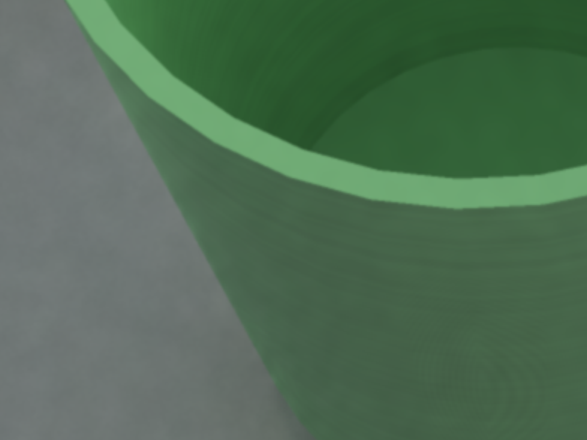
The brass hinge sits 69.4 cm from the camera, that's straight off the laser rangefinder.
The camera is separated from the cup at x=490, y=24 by 49.4 cm.
